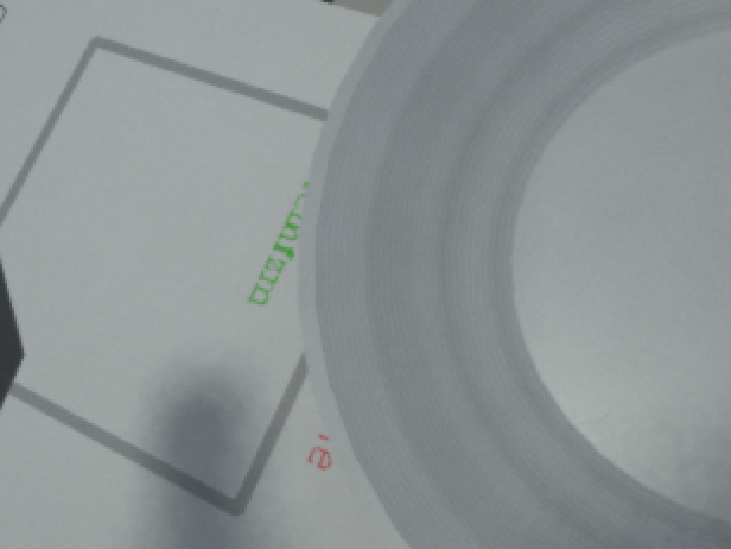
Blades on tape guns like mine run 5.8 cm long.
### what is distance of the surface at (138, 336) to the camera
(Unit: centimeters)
The camera is 17.8 cm from the surface at (138, 336).

